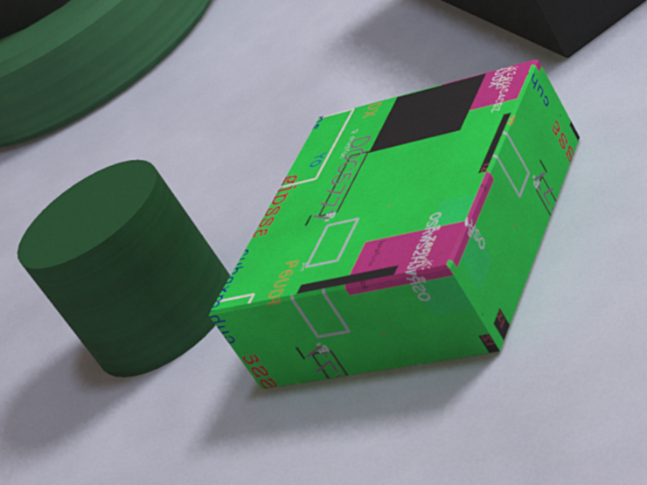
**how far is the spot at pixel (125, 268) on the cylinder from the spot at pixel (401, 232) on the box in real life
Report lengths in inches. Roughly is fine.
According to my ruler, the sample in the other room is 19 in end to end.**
4 in

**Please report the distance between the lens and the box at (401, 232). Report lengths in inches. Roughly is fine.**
16 in

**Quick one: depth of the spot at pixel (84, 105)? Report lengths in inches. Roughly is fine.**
26 in

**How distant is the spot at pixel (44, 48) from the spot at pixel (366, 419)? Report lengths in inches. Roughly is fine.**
11 in

